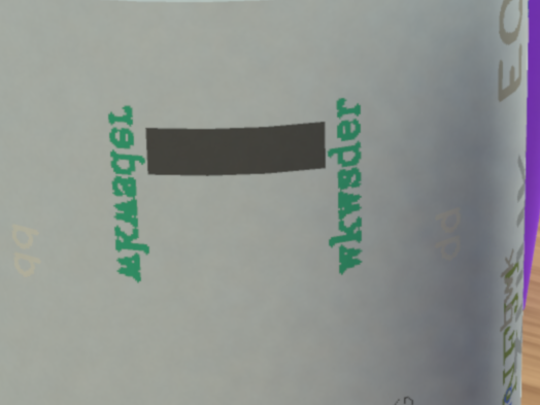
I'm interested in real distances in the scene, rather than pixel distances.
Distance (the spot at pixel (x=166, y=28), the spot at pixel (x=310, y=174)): 2.4 cm
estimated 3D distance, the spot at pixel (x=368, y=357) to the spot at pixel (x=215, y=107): 3.7 cm
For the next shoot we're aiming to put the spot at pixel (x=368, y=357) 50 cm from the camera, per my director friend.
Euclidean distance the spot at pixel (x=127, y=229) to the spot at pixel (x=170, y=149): 1.1 cm
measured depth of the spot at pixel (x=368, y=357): 25.4 cm
